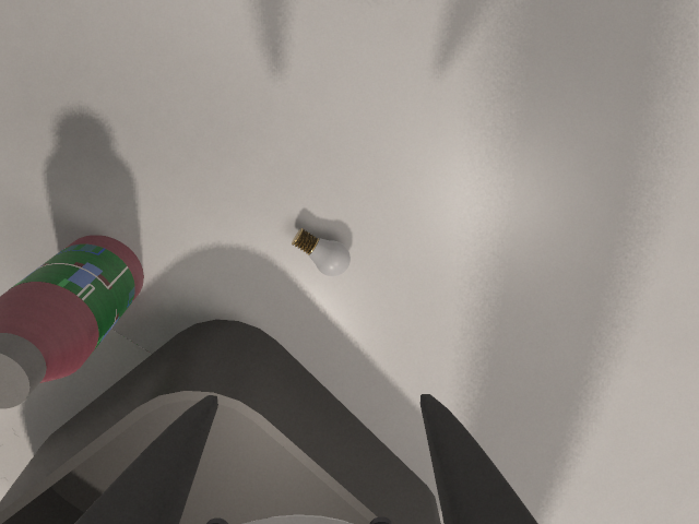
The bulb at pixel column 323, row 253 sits 285 millimeters from the camera.
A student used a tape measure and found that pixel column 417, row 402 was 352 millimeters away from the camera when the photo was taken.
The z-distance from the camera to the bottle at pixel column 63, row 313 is 229 millimeters.
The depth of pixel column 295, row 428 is 280 millimeters.
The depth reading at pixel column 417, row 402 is 352 millimeters.
